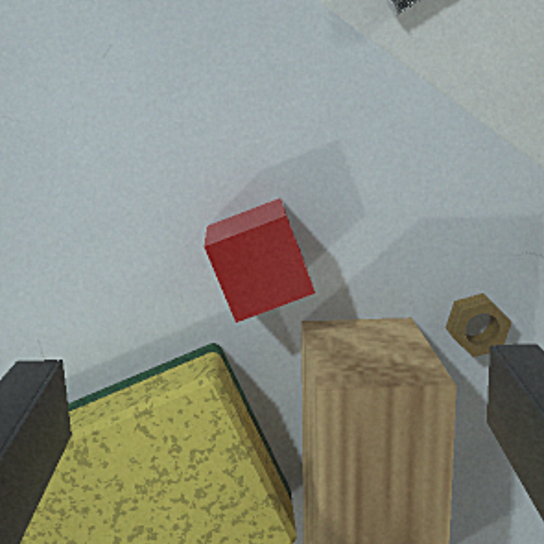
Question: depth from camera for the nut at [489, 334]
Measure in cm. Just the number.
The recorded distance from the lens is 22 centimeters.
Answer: 22

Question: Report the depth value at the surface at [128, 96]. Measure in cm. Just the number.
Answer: 19.7

